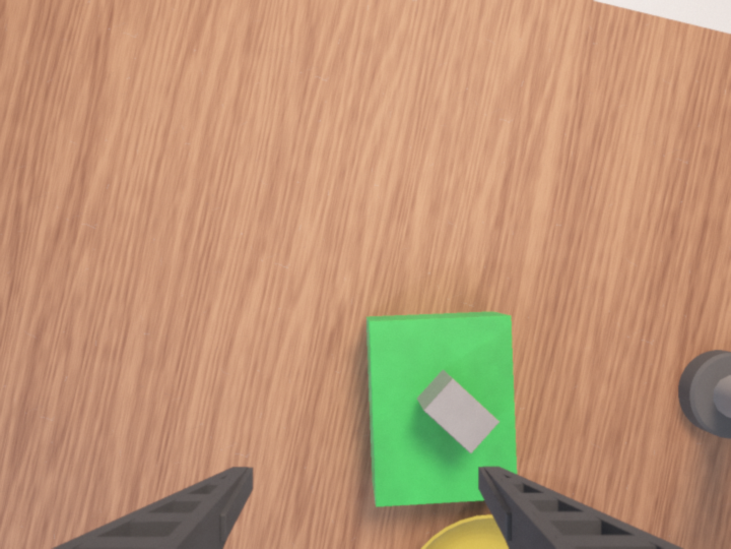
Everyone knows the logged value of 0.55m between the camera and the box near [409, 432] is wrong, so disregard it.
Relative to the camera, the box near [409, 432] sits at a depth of 0.42m.
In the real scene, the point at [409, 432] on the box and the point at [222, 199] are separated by 0.3m, point to point.
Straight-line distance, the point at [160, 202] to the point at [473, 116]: 0.34m.
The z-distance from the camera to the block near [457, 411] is 0.39m.
